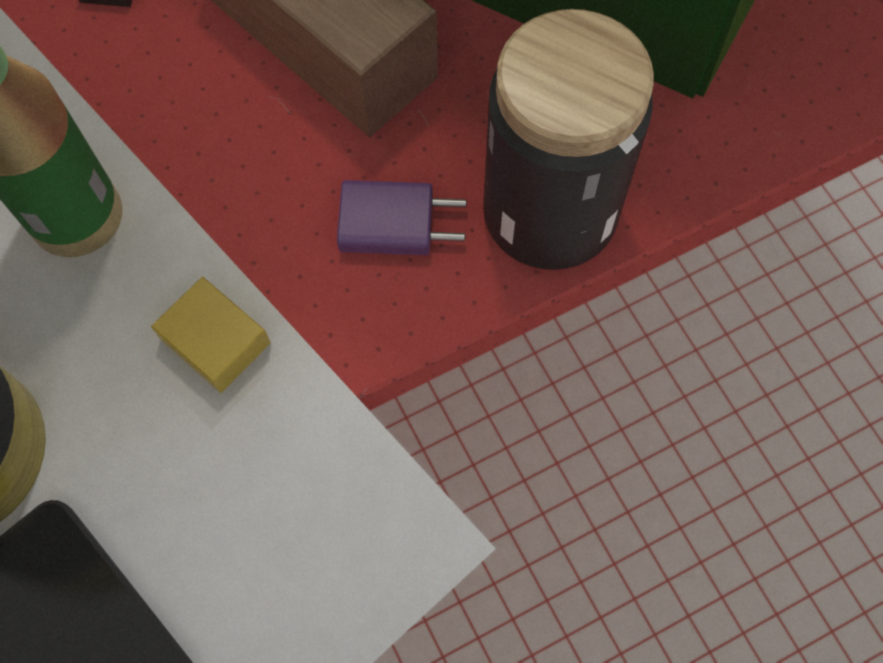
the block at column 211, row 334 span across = 46 mm.
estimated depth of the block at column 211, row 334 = 521 mm.
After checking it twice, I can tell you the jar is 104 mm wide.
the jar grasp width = 104 mm.
